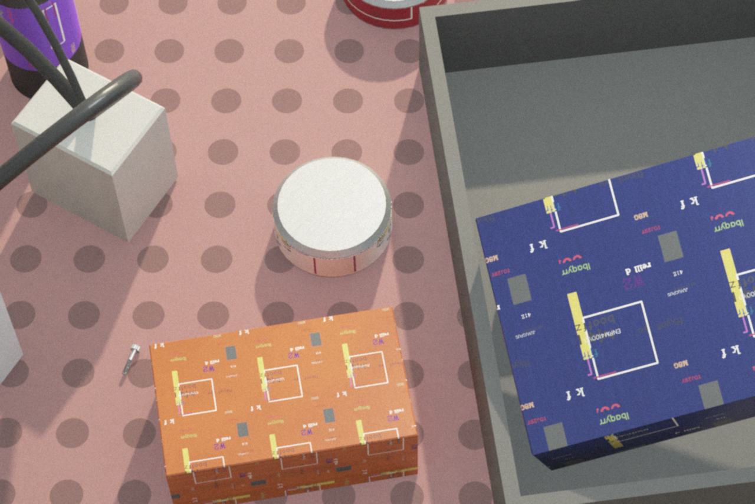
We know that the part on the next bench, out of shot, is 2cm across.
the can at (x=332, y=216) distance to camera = 143cm
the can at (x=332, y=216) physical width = 8cm
